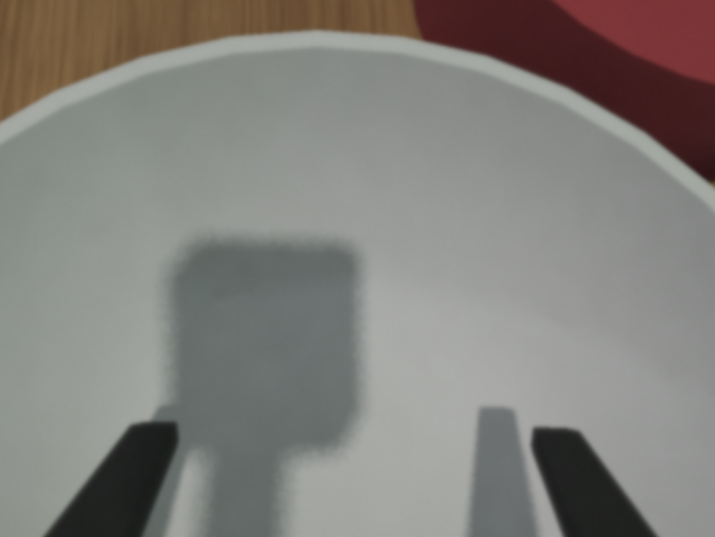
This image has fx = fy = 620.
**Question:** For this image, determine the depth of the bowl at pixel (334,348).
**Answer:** 0.131 meters

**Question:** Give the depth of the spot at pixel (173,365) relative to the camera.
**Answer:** 0.127 meters

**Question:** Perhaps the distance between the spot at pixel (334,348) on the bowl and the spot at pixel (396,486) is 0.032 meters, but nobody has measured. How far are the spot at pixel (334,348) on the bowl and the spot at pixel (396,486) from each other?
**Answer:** 0.03 meters

